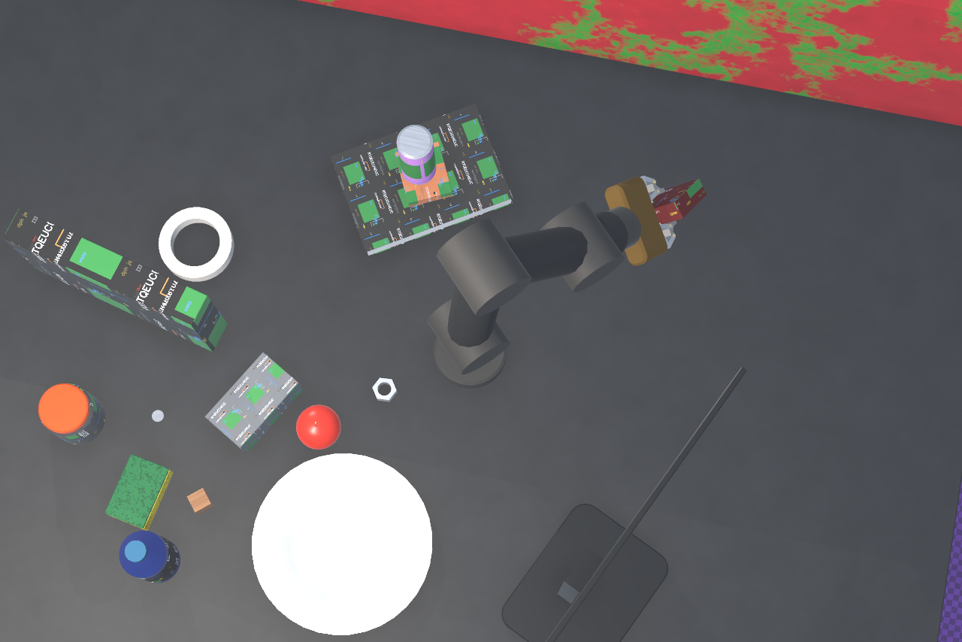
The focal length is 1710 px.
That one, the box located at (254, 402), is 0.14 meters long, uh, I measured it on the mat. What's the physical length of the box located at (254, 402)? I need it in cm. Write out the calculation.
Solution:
Real size = 14.0 cm (as stated)
So the length is 14.0 cm.
